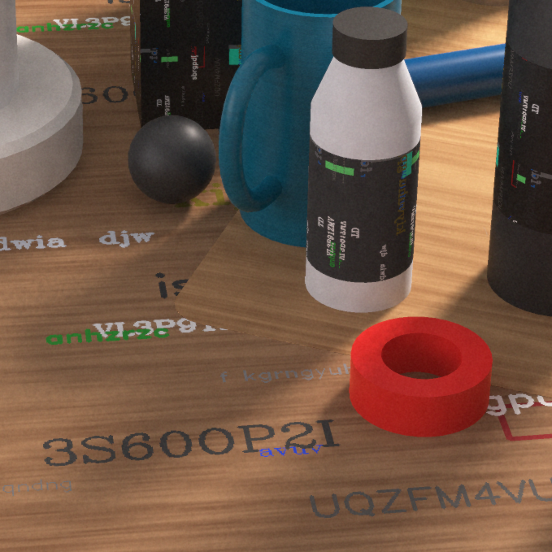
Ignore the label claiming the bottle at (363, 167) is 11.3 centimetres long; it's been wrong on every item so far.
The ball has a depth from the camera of 99.2 centimetres.
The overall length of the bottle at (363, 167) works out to 12.9 centimetres.
